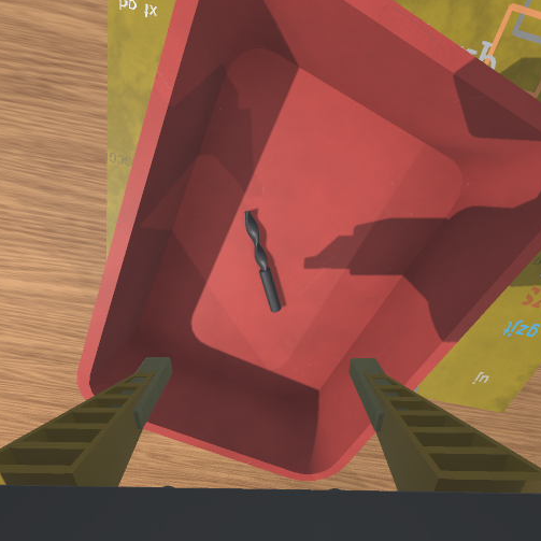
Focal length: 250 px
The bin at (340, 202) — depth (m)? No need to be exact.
0.19 meters
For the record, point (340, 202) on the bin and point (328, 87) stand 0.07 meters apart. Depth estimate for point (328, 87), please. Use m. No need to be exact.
0.16 meters
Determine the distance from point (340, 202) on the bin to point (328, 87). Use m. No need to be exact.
0.07 meters
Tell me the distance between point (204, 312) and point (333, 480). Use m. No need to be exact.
0.26 meters
